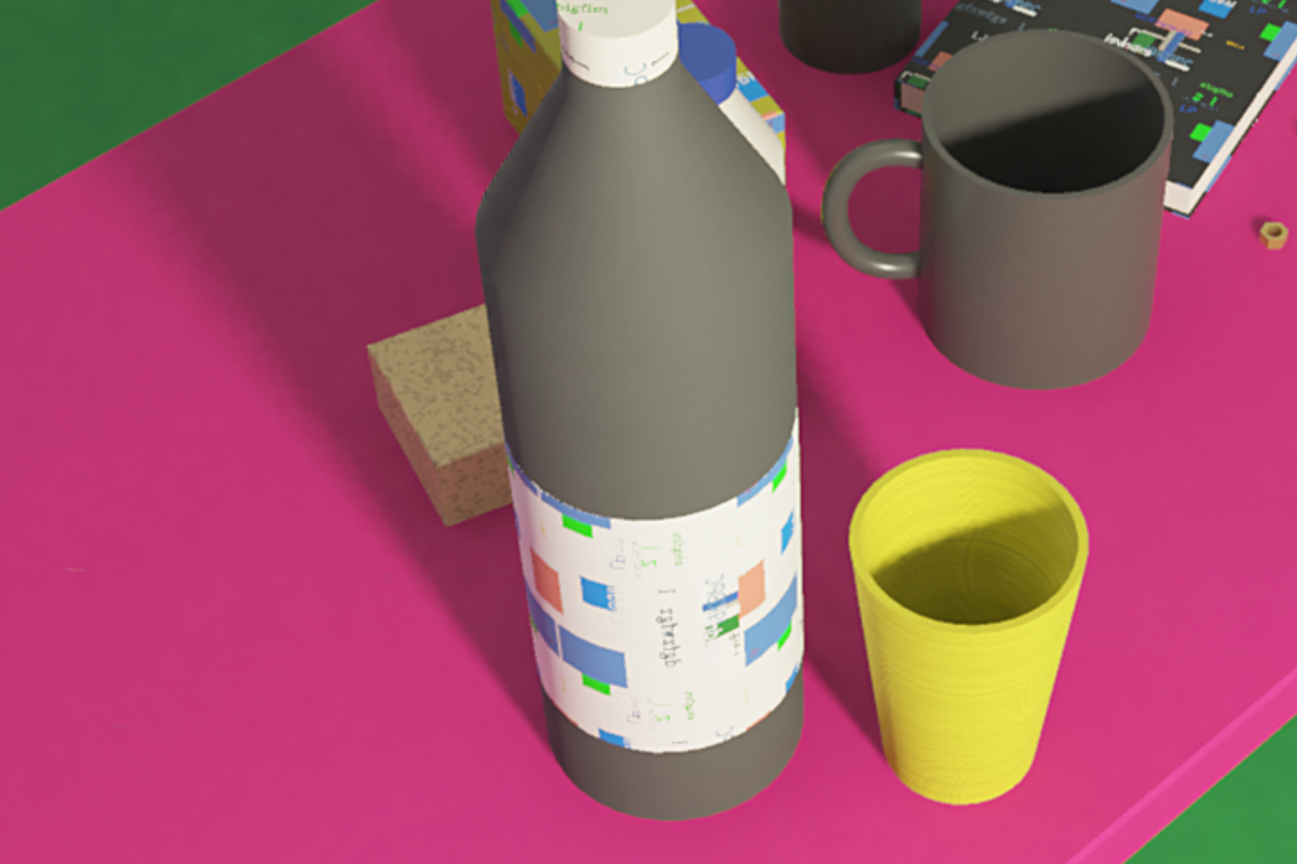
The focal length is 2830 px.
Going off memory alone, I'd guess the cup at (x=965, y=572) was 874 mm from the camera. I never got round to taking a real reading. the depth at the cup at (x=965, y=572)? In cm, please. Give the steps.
Real size ≈ 6.7 cm
Endpoints: (859, 597), (1061, 651)
Size in the image = √((1061 - 859)² + (651 - 597)²) = 209 px
Depth = focal length · real size / size in the image = 2830 · 6.7 / 209 = 90.7 cm
